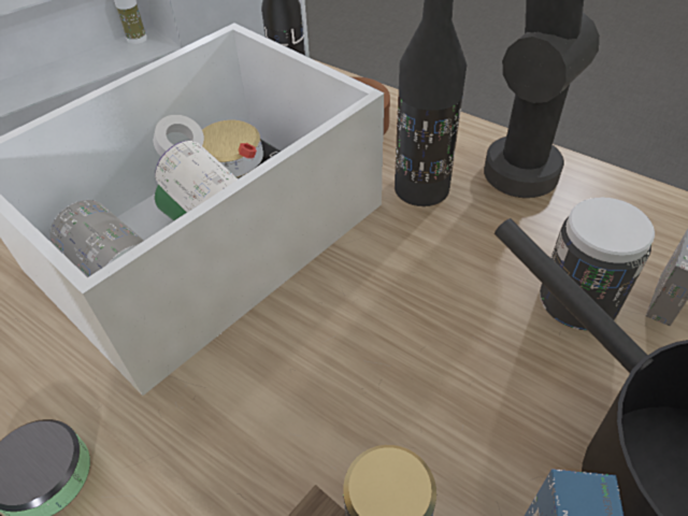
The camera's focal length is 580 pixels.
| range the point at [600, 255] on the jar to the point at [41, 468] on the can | 54.6 centimeters |
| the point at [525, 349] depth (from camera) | 62.5 centimeters |
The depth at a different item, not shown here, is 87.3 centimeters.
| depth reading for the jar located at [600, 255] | 55.3 centimeters |
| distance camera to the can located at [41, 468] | 51.8 centimeters |
